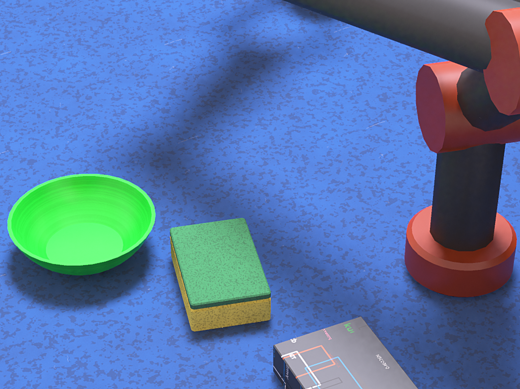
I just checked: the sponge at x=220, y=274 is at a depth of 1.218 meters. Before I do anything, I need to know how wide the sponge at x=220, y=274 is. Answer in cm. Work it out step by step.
Depth = 121.8 cm (given)
Endpoints: (177, 280), (262, 267)
Apparent size = sqrt((262 - 177)^2 + (280 - 267)^2) = 86 px
Focal length ≈ 1380 px
Actual size = depth * apparent size / focal length = 121.8 * 86 / 1380 = 7.6 cm
